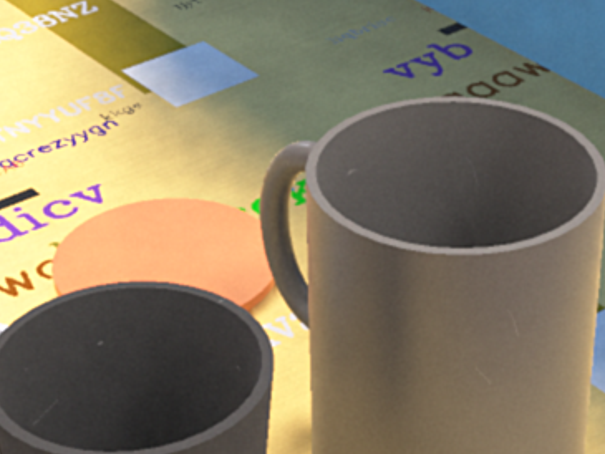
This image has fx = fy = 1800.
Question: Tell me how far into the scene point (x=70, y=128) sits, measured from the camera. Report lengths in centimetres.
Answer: The camera is 77 centimetres from point (x=70, y=128).

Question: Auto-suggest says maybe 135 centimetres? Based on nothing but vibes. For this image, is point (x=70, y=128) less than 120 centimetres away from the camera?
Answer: yes

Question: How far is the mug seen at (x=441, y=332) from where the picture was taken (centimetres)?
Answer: It's 51 centimetres away.

